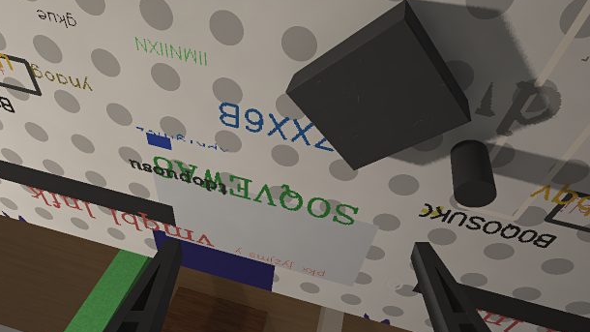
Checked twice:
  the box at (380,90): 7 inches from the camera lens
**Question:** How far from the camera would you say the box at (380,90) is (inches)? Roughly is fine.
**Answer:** 7

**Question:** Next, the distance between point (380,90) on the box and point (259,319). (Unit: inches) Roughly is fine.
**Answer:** 100

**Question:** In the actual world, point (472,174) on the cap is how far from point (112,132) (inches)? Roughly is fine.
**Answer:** 9

